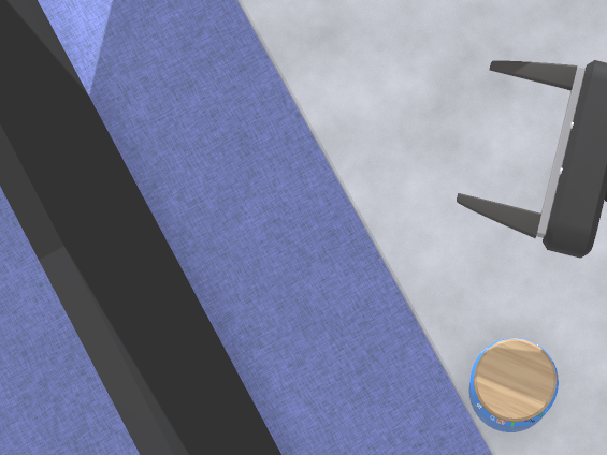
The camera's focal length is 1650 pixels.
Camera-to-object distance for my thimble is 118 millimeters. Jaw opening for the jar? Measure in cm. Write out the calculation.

Distance ≈ 120.1 cm
Opposite edges: (470, 385), (558, 385)
Span in the image = 558 - 470 = 88 px
Actual span = distance · span in the image / focal length = 120.1 · 88 / 1650 = 6.4 cm
